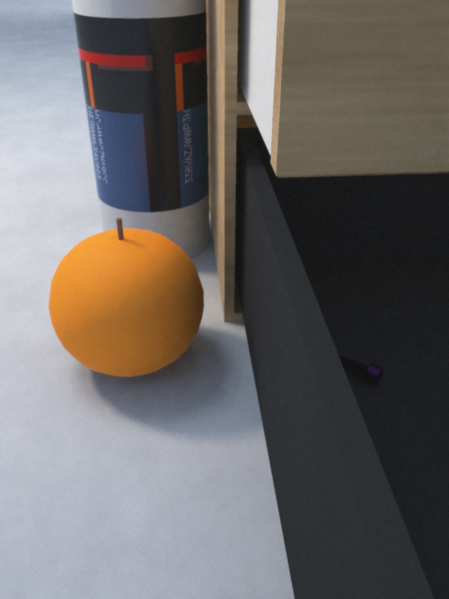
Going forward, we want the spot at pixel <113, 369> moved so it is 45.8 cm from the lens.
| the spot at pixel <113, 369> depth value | 25.5 cm |
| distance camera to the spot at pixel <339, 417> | 12.7 cm |
